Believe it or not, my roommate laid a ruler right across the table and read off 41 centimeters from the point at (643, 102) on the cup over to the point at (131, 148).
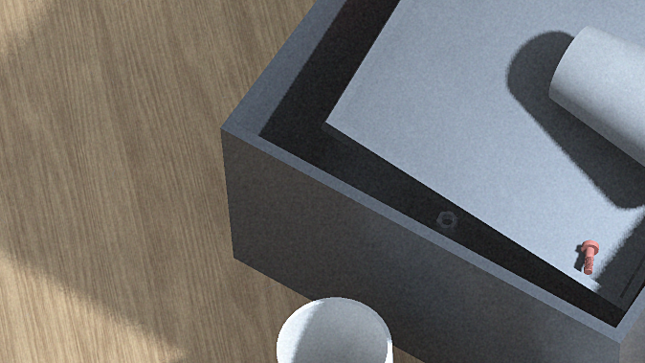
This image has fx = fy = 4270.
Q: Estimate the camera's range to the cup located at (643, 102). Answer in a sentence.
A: The cup located at (643, 102) sits 282 centimeters from the camera.
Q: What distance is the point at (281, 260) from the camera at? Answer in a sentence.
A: The camera depth at the point at (281, 260) is 295 centimeters.
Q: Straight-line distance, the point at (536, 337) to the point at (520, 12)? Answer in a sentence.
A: Measured point to point, the point at (536, 337) and the point at (520, 12) are 24 centimeters apart.
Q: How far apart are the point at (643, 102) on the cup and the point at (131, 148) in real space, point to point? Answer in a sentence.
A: The direct distance between the point at (643, 102) on the cup and the point at (131, 148) works out to 41 centimeters.
